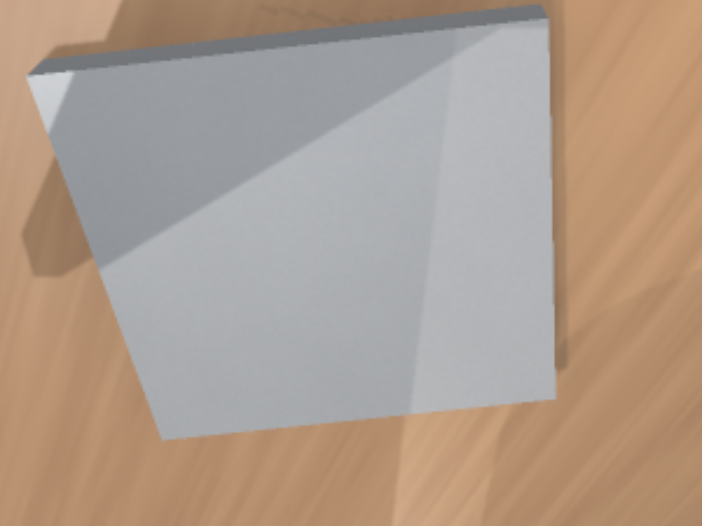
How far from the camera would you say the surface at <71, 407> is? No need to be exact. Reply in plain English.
The surface at <71, 407> has a depth from the camera of 5 inches.
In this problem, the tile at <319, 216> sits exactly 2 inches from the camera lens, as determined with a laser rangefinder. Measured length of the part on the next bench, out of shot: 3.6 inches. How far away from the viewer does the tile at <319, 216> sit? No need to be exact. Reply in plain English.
Seen from the camera, the tile at <319, 216> lies at a depth of 2 inches.
